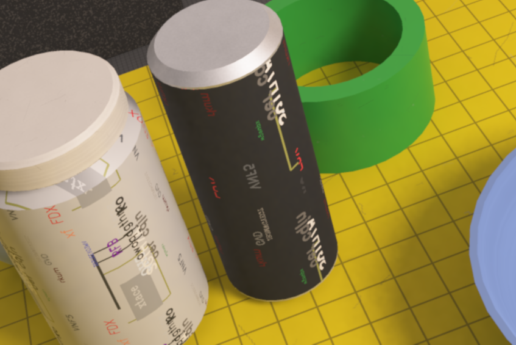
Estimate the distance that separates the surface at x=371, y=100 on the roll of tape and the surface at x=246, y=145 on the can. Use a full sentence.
In the real scene, the surface at x=371, y=100 on the roll of tape and the surface at x=246, y=145 on the can are separated by 0.109 m, point to point.
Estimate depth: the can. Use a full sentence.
Along the camera's viewing axis, the can is 0.388 m out.
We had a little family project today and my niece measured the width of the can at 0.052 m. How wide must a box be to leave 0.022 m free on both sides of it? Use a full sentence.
Going by the figure you gave, it's 0.096 m.
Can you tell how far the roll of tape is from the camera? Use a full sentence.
The depth at the roll of tape is 0.484 m.
